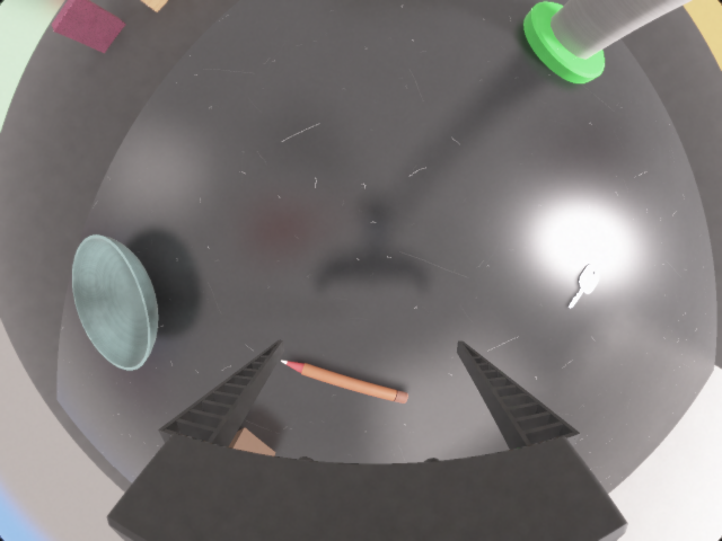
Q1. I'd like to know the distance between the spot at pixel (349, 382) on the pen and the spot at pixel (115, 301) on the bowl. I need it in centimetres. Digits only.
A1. 27.5

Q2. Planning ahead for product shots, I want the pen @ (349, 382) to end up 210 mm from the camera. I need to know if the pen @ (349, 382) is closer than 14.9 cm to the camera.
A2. no

